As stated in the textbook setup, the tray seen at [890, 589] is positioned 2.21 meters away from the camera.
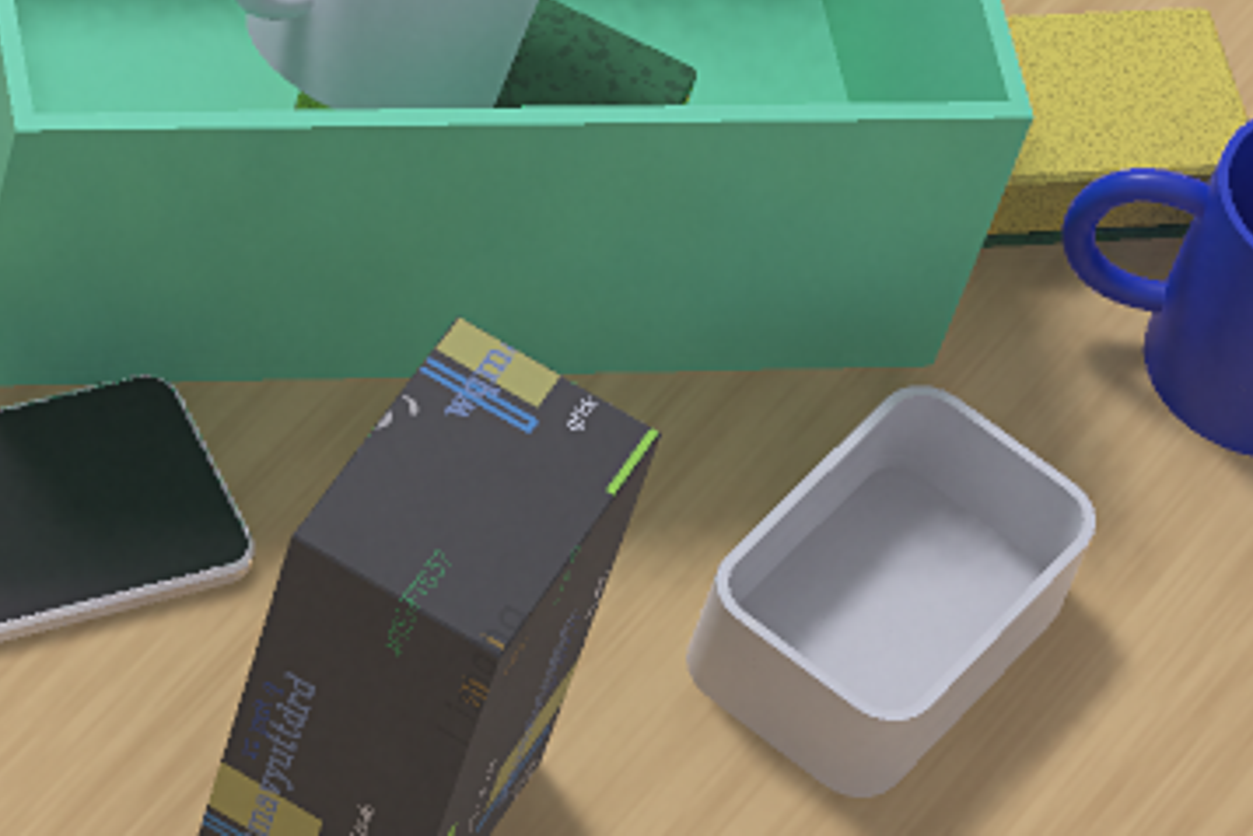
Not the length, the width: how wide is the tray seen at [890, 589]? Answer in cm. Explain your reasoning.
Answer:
Distance = 221.0 cm (from the question)
Opposite edges: (791, 495), (988, 684)
Size in the image = √((988 − 791)² + (684 − 495)²) = 273 px
Focal length ≈ 7690 px
True size = distance × size in the image ÷ focal length = 221.0 × 273 ÷ 7690 = 7.8 cm
